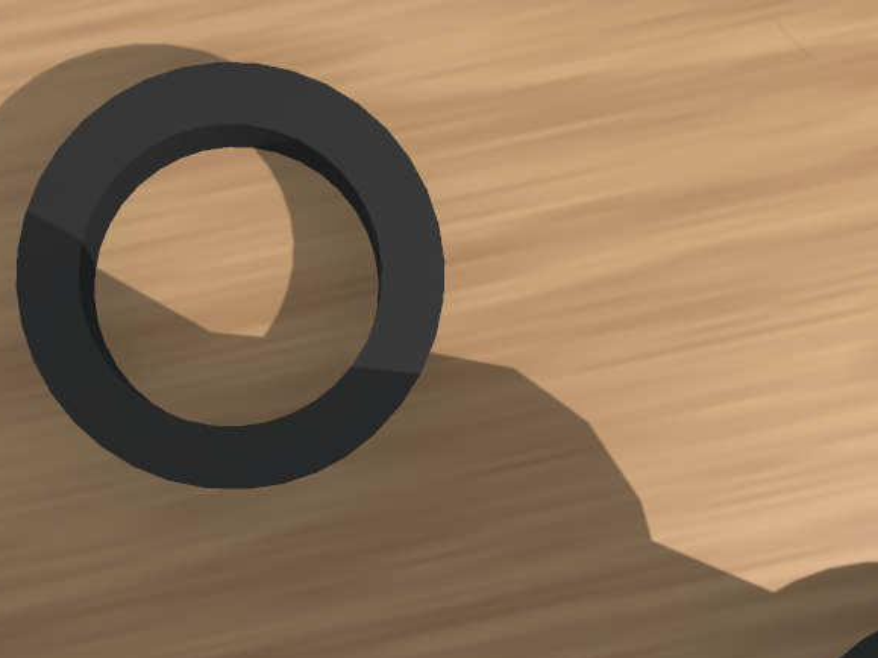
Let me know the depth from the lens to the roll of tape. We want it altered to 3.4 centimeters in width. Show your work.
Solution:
True span ≈ 10.7 cm
Edges: (17, 275), (443, 275)
Apparent span = 443 − 17 = 426 px
Focal length ≈ 1410 px
Distance = focal length × true span / apparent span = 1410 × 10.7 / 426 = 35.4 cm
